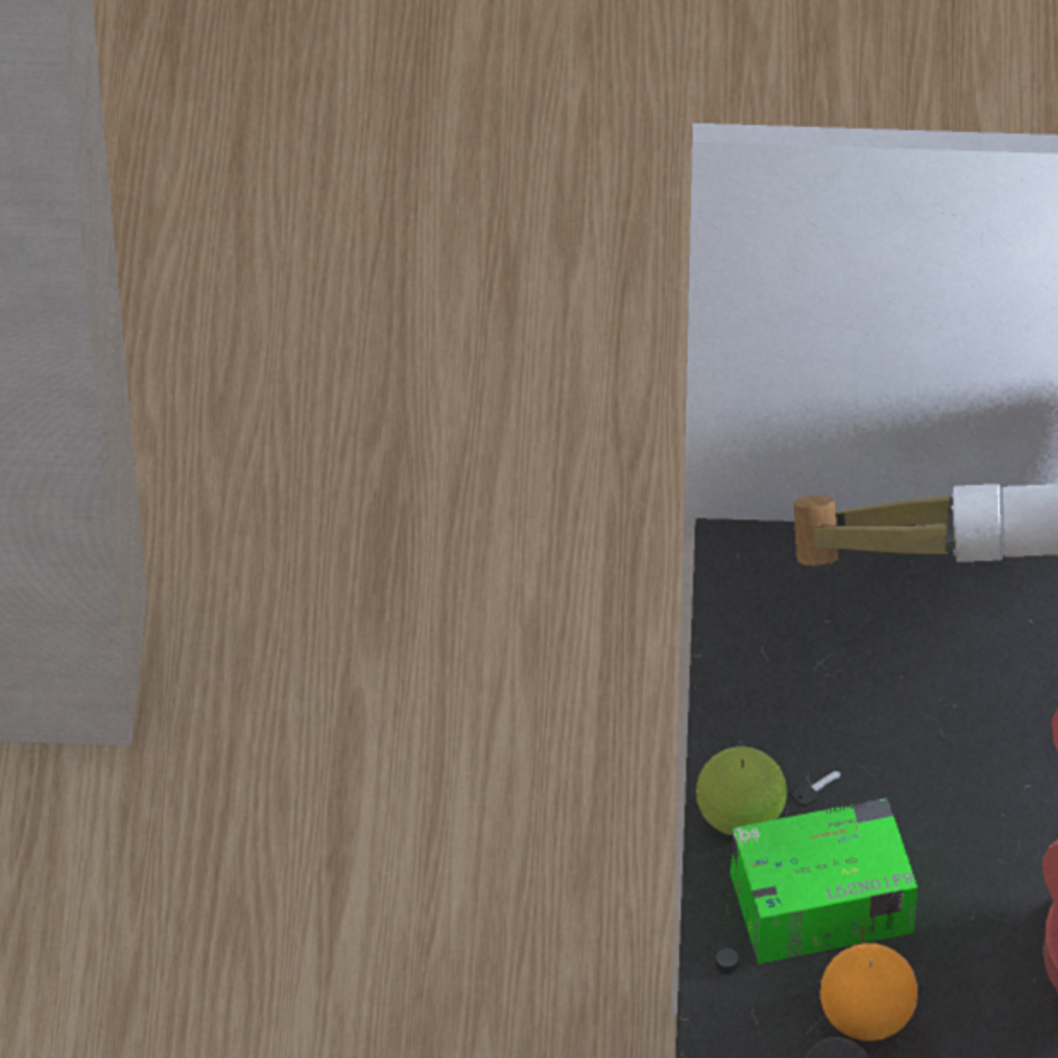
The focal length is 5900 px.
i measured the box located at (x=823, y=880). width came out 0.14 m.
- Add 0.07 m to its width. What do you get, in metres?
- 0.21 m
